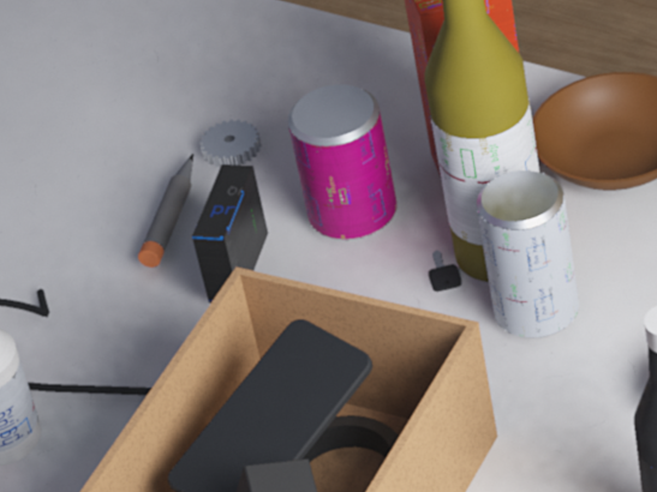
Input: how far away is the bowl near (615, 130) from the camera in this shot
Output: Estimated at 2.42 metres.
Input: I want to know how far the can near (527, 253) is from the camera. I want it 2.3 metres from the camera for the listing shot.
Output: The camera is 2.19 metres from the can near (527, 253).
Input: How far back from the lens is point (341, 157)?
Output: 2.31 metres from the camera.
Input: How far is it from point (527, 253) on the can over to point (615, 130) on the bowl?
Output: Around 0.26 metres.
